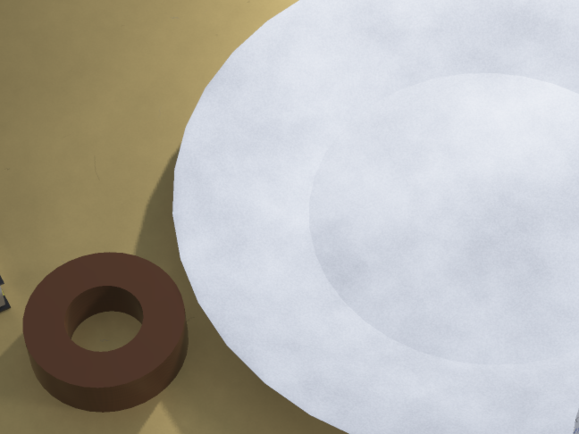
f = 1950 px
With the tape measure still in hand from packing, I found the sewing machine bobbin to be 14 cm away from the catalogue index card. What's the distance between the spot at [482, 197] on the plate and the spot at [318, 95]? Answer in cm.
roughly 8.9 cm
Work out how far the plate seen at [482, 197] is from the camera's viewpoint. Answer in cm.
roughly 83.8 cm
